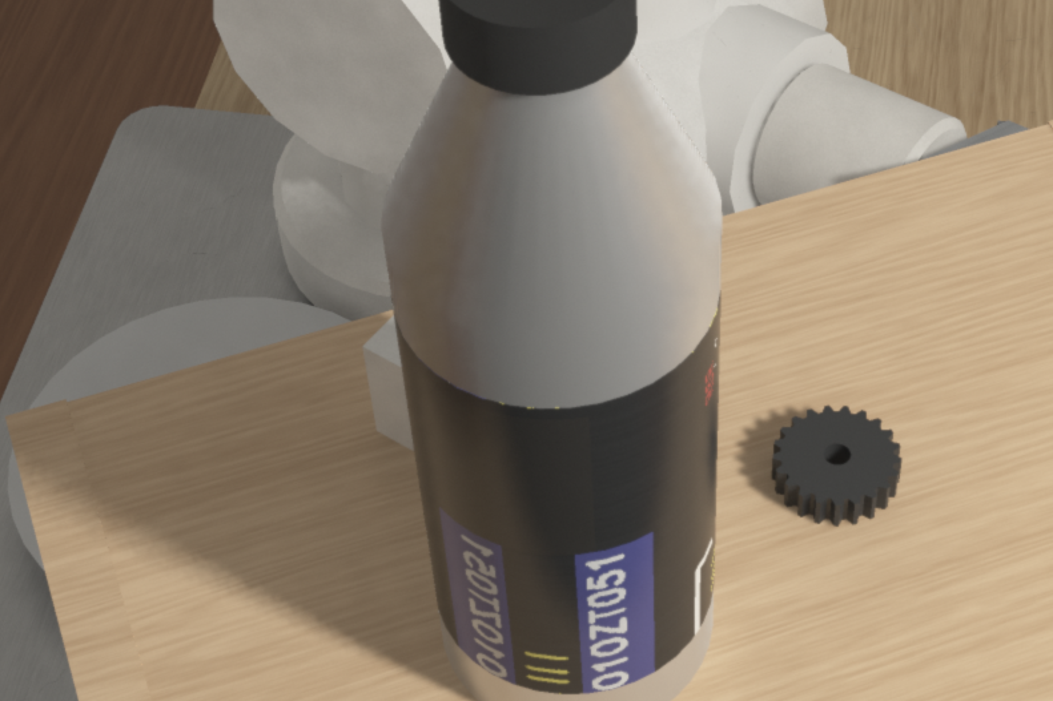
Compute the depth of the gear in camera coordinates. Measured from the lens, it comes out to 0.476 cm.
About 0.476 metres, going by the photo. Is 0.476 cm a typo?
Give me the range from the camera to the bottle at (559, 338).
0.351 metres.
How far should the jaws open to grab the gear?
0.028 metres.
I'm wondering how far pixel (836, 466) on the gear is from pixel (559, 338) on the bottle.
0.139 metres.
